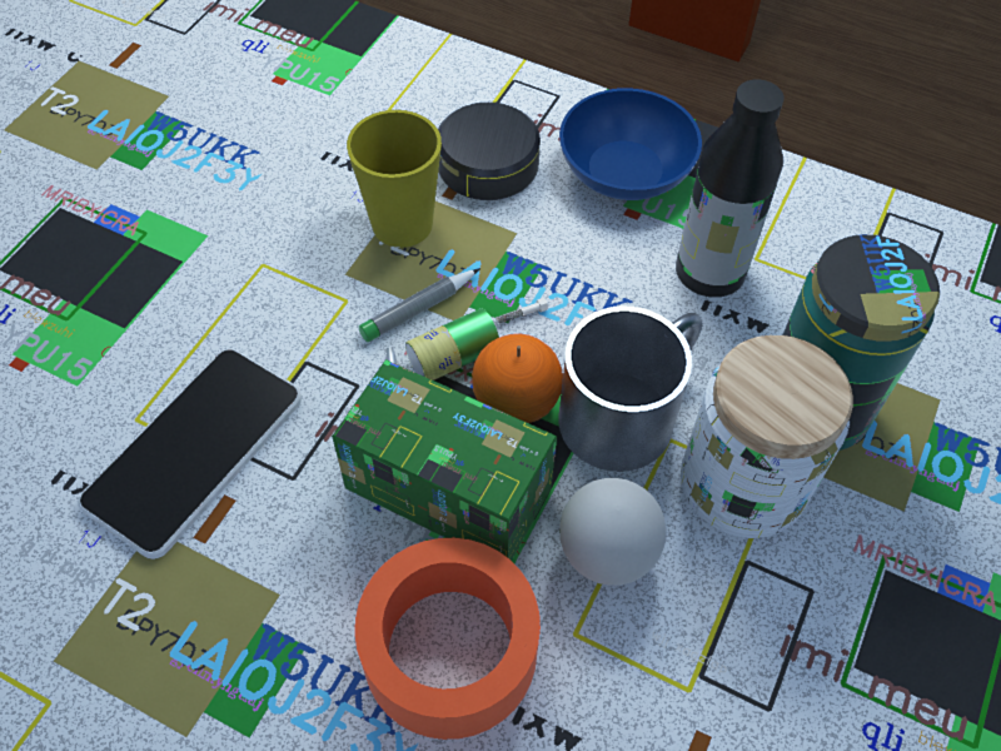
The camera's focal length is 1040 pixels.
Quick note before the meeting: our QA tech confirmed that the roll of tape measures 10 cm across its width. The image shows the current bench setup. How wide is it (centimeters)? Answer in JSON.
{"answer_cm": 10}
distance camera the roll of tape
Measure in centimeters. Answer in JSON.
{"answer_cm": 61.1}
